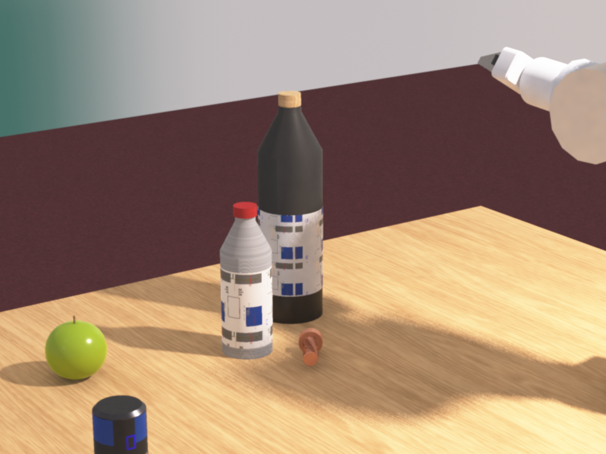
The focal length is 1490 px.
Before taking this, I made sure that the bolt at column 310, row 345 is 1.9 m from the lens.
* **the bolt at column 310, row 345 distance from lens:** 1.9 m
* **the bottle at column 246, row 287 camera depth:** 1.89 m
